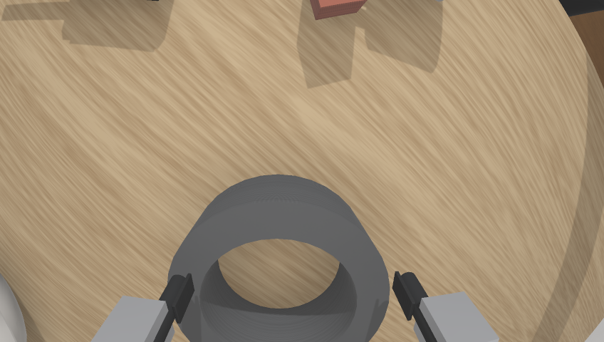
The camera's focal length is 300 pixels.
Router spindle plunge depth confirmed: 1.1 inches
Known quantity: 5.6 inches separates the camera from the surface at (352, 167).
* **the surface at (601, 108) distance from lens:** 5.7 inches
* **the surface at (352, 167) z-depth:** 5.6 inches
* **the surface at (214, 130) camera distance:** 5.3 inches
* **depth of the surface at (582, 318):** 7.7 inches
